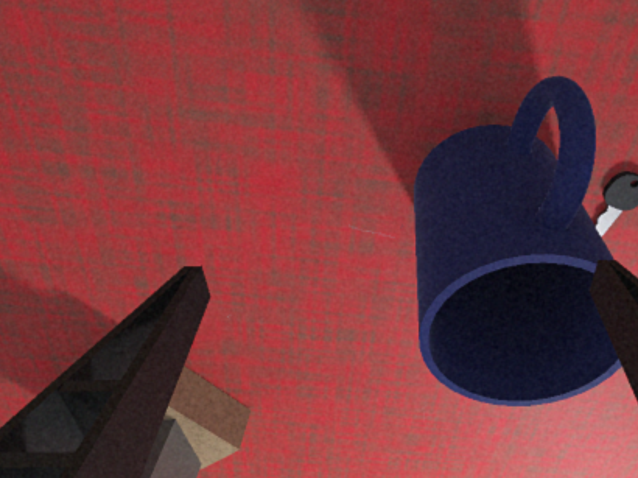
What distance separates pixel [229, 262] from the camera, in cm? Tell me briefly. The distance from the camera to pixel [229, 262] is 26.2 cm.
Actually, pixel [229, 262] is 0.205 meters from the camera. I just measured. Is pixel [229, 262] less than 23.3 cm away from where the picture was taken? Yes
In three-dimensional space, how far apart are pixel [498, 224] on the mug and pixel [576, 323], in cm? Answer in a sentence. Between pixel [498, 224] on the mug and pixel [576, 323], the distance is 4.9 cm.
